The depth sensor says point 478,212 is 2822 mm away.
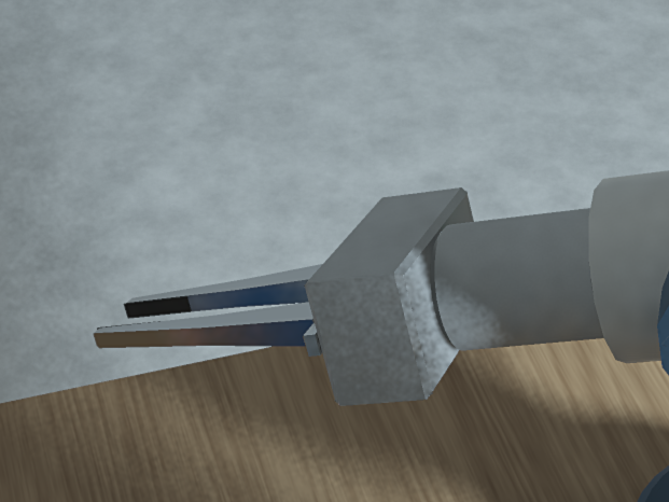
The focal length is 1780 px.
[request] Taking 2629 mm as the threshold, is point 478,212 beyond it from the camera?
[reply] yep
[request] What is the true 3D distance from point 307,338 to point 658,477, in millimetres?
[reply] Straight line: 256 mm.
